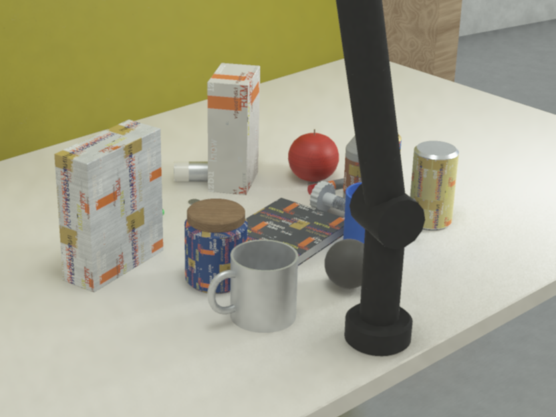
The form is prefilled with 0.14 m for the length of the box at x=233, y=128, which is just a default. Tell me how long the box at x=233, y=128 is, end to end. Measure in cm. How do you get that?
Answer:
Distance ~ 182.4 cm
Edges: (233, 64), (233, 193)
Apparent size = 193 - 64 = 129 px
Focal length ~ 1150 px
Real size = distance * apparent size / focal length = 182.4 * 129 / 1150 = 20.5 cm
